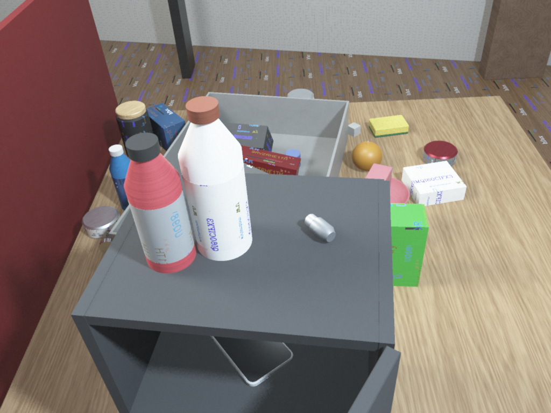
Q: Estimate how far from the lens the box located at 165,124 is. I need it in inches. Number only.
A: 55.4
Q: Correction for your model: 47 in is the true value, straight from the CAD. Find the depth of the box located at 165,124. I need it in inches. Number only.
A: 47
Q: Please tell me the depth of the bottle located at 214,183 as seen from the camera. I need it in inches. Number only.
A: 16.4
